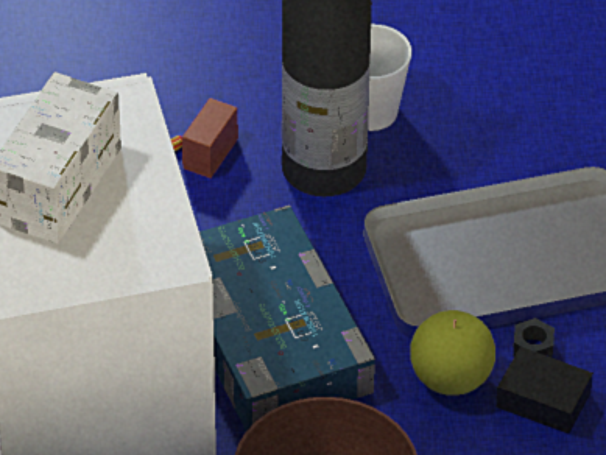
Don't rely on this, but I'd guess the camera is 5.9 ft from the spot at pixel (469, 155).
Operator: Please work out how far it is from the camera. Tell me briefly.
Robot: About 10.7 ft from the camera.
